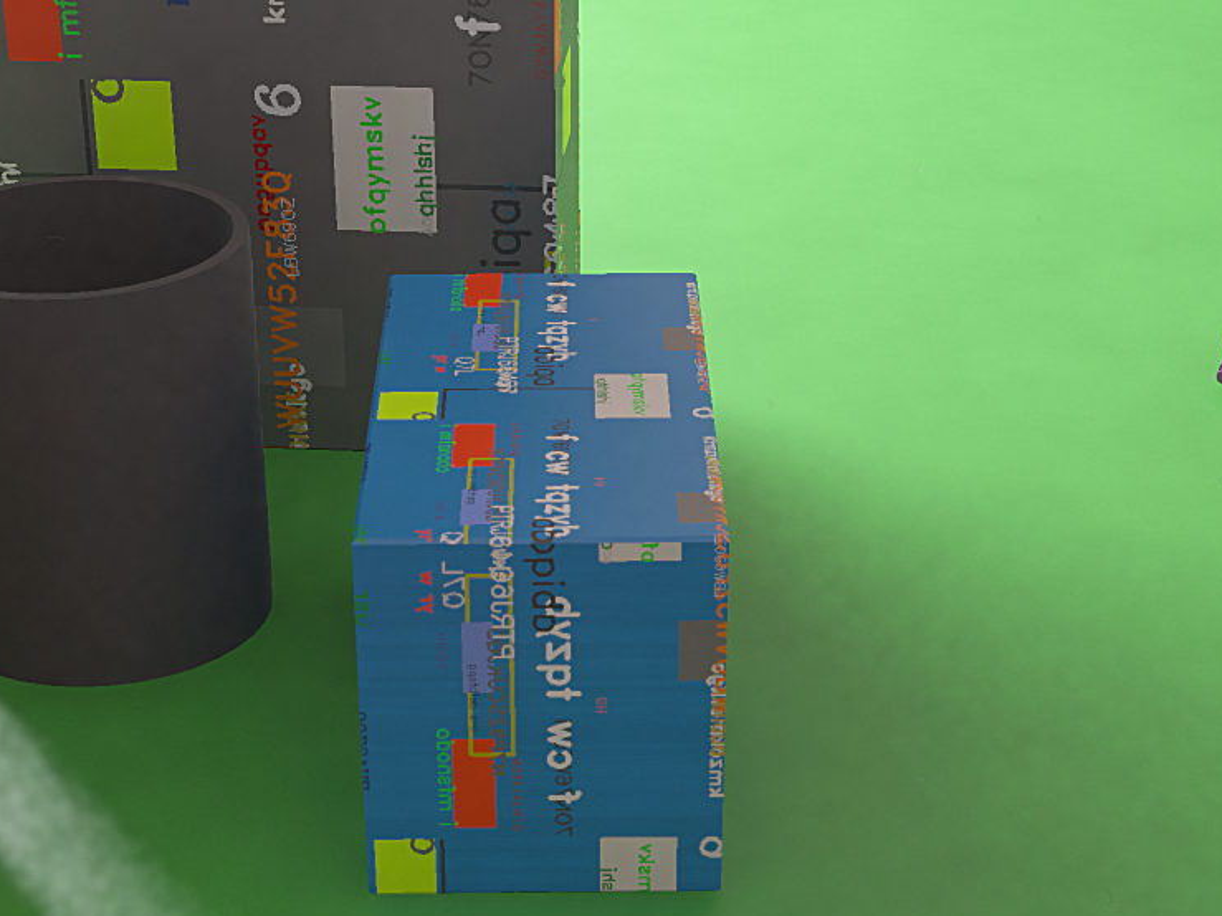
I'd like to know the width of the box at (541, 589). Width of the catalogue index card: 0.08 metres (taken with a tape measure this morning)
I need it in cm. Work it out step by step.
Depth ≈ 47.1 cm
Edge pixels: (354, 584), (726, 581)
Apparent span = √((726 - 354)² + (584 - 581)²) = 372 px
Focal length ≈ 2790 px
True span = depth · apparent span / focal length = 47.1 · 372 / 2790 = 6.3 cm
